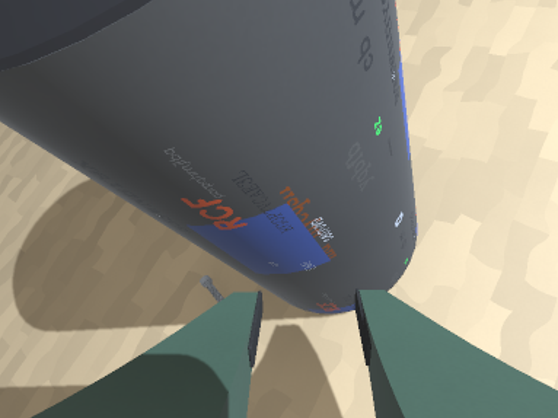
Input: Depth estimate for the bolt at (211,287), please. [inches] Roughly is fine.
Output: roughly 6 inches
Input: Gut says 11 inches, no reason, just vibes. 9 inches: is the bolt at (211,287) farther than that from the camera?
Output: no
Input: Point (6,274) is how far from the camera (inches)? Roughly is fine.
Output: roughly 8 inches
